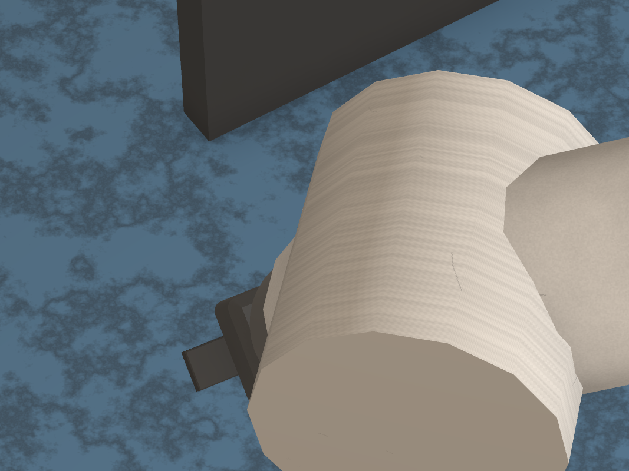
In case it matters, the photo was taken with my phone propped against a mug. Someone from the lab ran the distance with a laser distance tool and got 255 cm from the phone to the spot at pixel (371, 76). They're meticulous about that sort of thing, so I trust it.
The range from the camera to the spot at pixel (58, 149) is 250 cm.
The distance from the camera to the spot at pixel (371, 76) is 255 cm.
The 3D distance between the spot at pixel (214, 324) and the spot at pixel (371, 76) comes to 29 cm.
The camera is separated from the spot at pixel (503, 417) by 103 cm.
